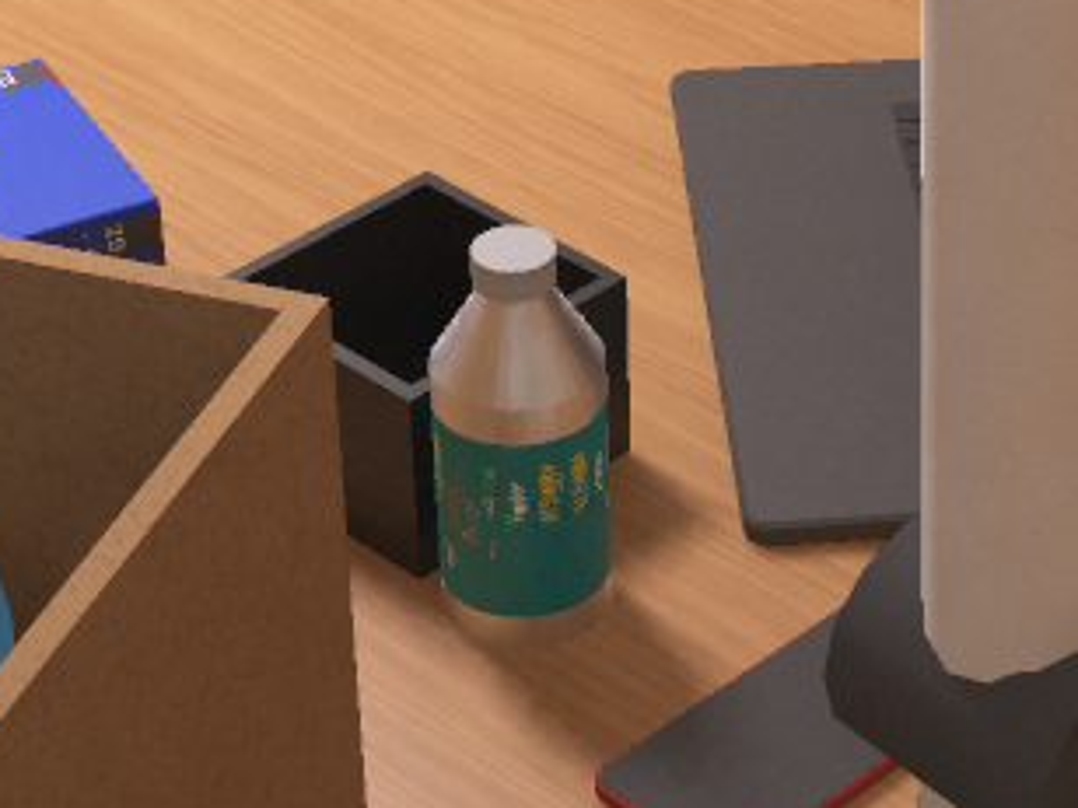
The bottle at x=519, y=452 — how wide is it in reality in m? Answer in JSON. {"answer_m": 0.06}
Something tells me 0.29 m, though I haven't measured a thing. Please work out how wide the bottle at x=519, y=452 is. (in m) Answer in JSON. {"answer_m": 0.06}
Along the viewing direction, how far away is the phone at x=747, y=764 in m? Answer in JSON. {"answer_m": 1.27}
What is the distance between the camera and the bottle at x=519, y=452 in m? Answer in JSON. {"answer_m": 1.29}
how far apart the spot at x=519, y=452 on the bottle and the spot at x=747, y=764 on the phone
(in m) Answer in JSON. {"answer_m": 0.14}
